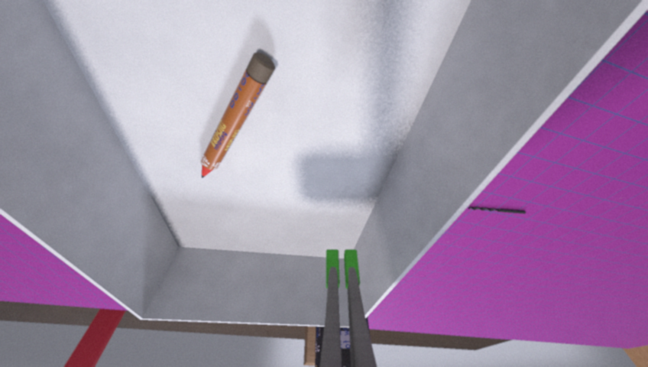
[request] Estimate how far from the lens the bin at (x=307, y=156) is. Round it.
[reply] About 16 cm
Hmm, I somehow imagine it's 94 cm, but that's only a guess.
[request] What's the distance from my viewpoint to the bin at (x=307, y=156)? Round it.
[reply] About 16 cm
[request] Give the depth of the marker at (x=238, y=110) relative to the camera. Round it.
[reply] About 13 cm
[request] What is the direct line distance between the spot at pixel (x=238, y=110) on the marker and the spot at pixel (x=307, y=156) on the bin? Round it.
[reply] About 6 cm
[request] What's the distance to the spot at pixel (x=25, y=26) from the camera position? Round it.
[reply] About 10 cm
